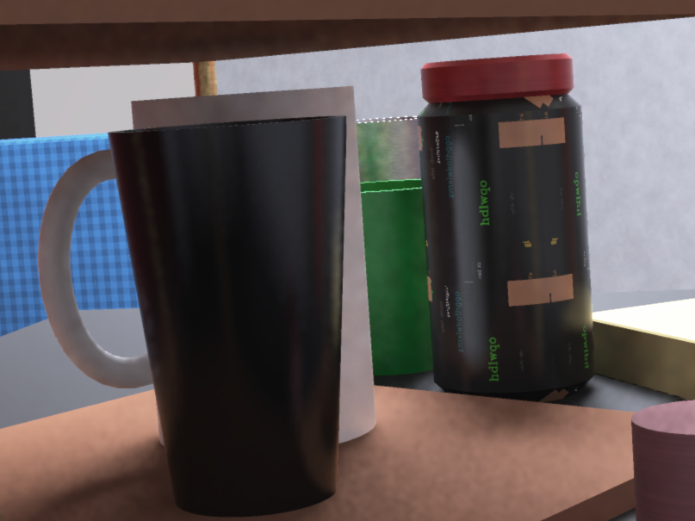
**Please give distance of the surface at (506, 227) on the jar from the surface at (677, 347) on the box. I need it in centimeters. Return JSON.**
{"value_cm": 7.7}

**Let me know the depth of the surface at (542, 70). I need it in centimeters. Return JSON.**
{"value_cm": 54.7}

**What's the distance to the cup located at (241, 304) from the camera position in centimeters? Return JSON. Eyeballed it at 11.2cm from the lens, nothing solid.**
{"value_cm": 39.5}

